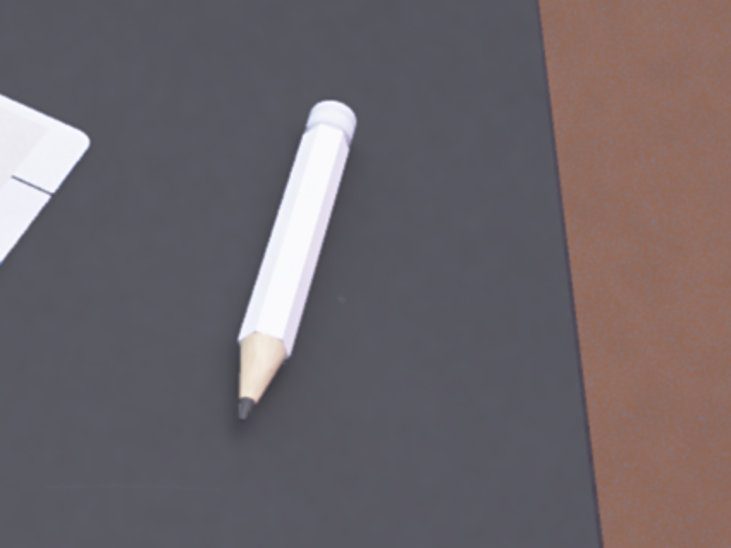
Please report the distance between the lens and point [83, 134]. 36 cm.
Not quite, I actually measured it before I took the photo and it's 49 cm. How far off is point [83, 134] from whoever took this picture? 49 cm.
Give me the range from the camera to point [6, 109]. 49 cm.
